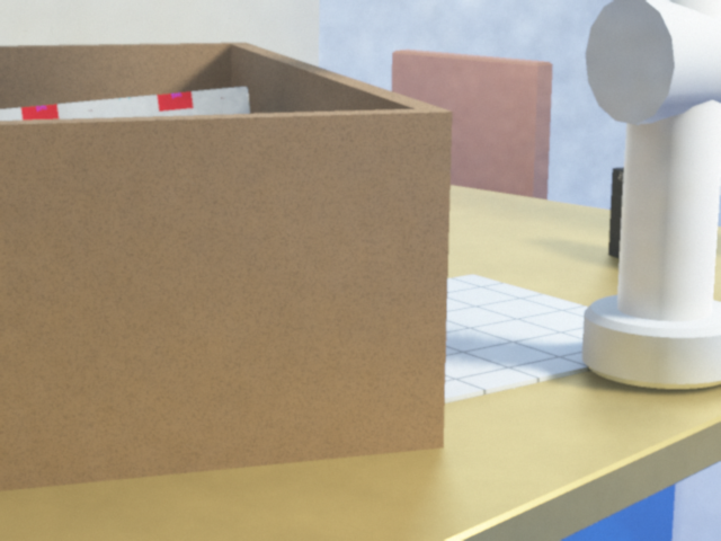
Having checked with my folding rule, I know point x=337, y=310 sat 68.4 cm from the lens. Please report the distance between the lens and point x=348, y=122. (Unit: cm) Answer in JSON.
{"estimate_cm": 66.8}

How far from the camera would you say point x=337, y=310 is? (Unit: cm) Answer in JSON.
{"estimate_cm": 68.4}

